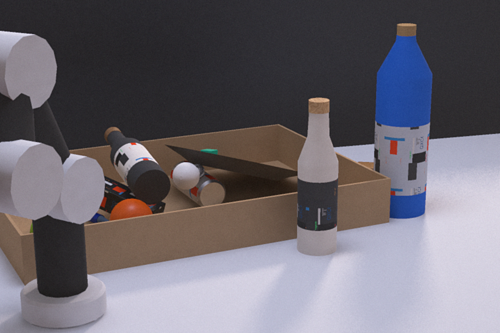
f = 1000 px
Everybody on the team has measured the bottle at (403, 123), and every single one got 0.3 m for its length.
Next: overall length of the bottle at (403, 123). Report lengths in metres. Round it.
0.3 m, going by the figure you gave.

